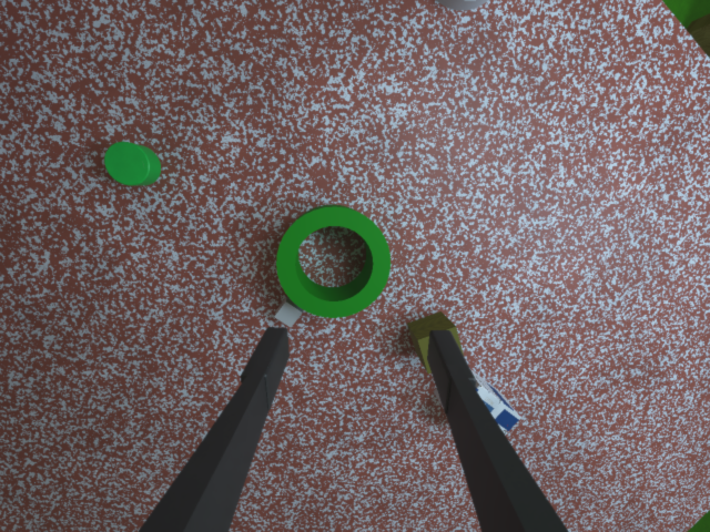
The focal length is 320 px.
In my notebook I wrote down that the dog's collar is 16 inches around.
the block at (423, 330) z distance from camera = 14 inches
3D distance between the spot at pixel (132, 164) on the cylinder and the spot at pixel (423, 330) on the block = 13 inches
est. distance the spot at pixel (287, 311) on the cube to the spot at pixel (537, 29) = 15 inches
